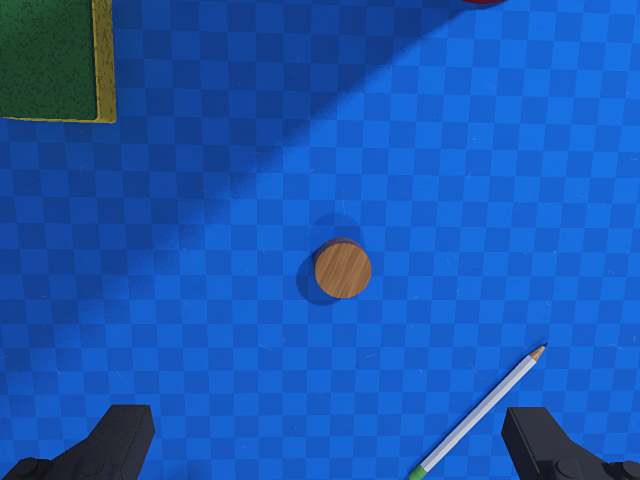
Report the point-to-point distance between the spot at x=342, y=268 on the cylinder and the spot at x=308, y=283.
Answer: roughly 1.3 inches
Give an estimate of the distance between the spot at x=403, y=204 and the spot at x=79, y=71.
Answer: roughly 8 inches
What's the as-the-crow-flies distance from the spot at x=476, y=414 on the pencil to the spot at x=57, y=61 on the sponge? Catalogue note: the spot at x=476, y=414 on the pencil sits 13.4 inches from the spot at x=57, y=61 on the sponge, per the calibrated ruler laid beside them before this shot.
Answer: 13.4 inches
